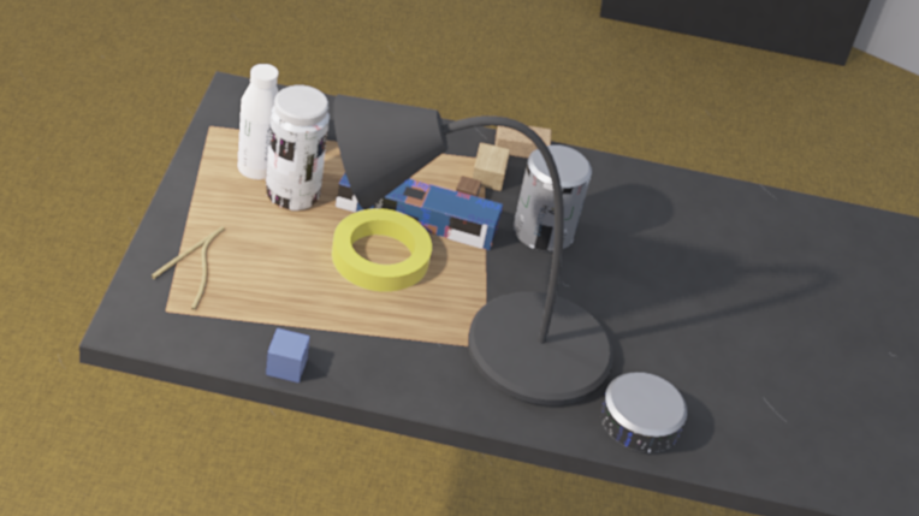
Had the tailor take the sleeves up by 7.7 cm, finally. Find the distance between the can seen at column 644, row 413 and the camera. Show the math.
Actual size: about 8.4 cm
Edges: (604, 399), (682, 425)
Size in the image = sqrt((682 - 604)^2 + (425 - 399)^2) = 82 px
Focal length: about 1410 px
Distance from the camera = focal length * actual size / size in the image = 1410 * 8.4 / 82 = 144.4 cm
